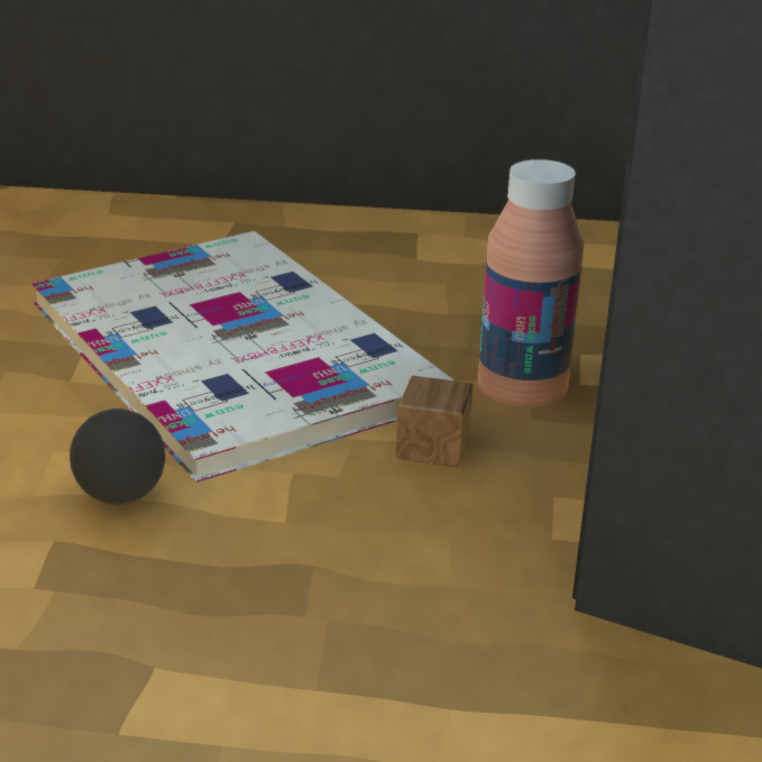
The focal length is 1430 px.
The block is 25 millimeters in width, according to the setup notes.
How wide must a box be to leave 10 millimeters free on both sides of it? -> 45 millimeters
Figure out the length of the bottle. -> 90 millimeters
